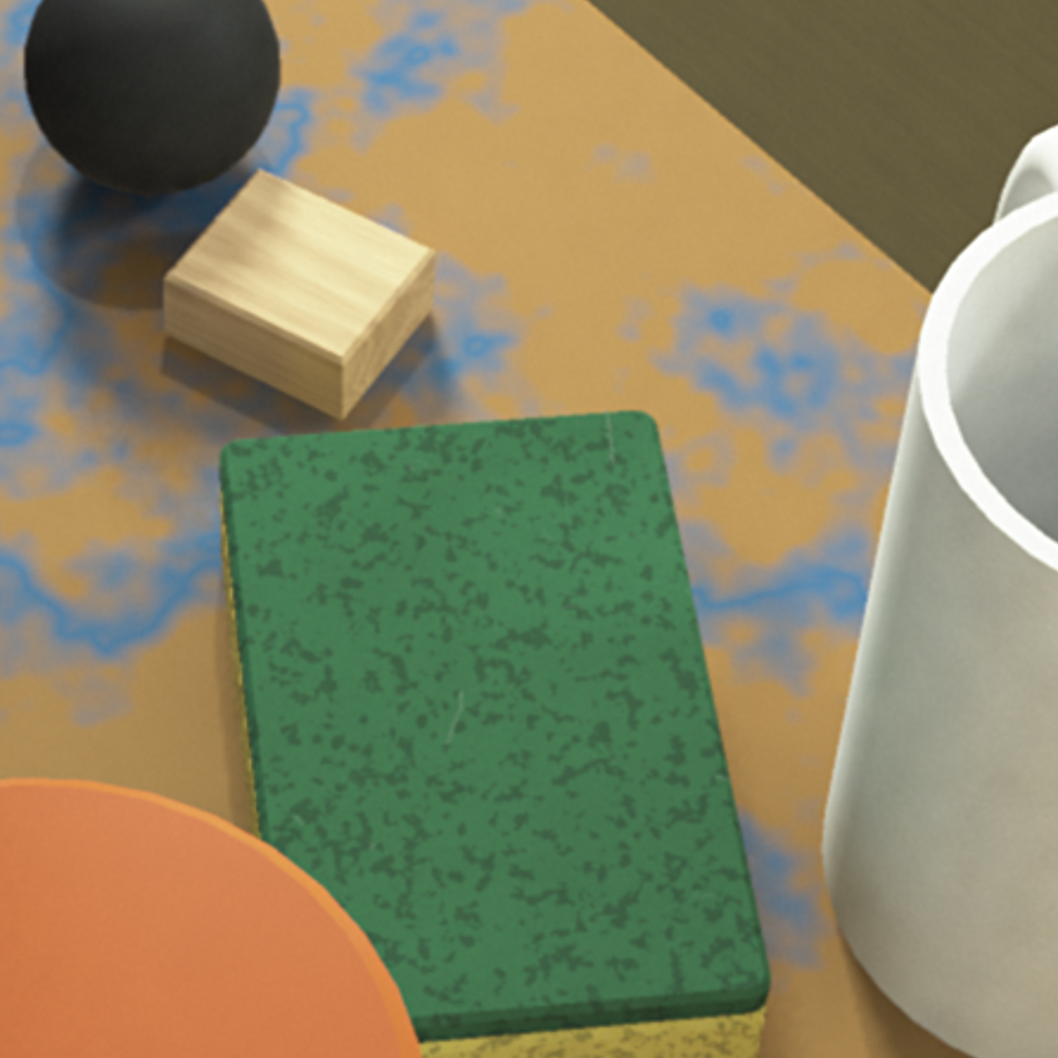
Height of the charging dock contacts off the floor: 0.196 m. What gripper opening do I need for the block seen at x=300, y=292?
Approx. 0.035 m
